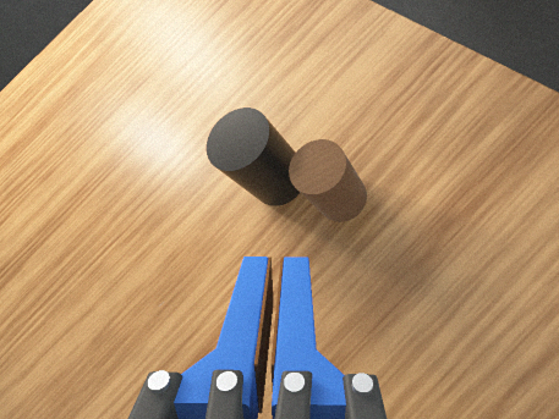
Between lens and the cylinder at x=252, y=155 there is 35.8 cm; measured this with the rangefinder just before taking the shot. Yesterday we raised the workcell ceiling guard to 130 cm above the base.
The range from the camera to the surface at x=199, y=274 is 45.8 cm.
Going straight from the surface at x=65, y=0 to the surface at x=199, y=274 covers 376.8 cm.
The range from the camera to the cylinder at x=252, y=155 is 35.8 cm.
